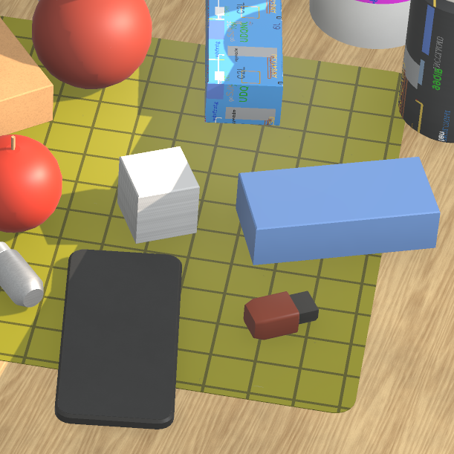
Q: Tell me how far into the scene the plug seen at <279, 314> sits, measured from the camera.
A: 1.95 m
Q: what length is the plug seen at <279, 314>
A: 0.05 m
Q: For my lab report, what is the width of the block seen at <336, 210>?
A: 0.06 m
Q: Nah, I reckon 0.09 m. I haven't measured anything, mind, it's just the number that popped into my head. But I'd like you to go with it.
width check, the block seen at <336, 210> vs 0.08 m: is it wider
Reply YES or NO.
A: NO
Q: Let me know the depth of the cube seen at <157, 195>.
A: 2 m
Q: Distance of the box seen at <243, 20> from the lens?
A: 2.14 m
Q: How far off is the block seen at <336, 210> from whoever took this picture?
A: 2 m
